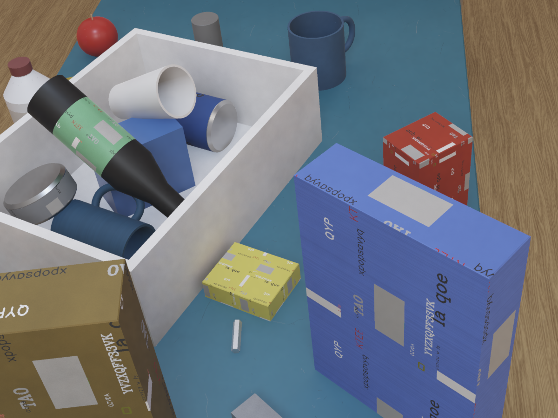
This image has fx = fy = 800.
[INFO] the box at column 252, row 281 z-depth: 894 mm
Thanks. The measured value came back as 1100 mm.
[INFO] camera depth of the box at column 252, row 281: 1100 mm
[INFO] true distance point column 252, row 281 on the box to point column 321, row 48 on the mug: 522 mm
